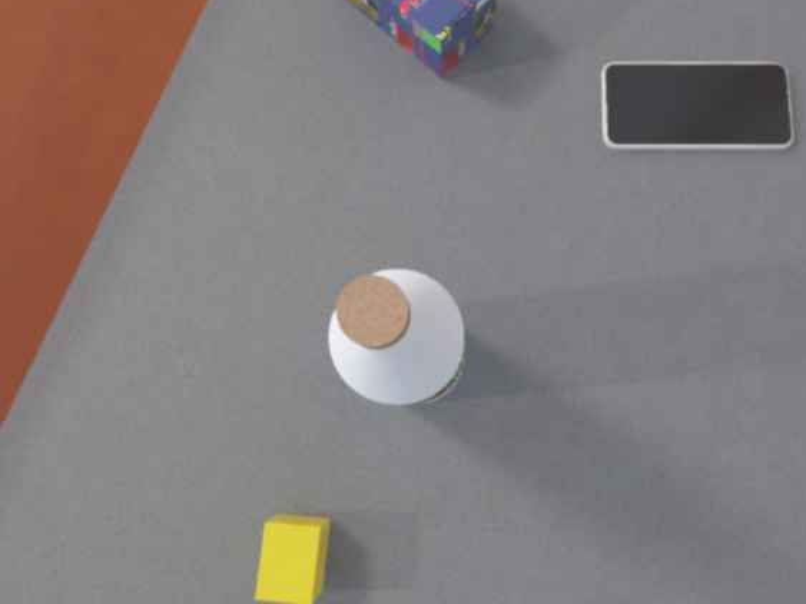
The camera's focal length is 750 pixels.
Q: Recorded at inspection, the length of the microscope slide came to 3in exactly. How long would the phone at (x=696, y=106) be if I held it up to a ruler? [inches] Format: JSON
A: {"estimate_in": 6.2}
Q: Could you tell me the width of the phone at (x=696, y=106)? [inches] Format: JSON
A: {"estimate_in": 3}
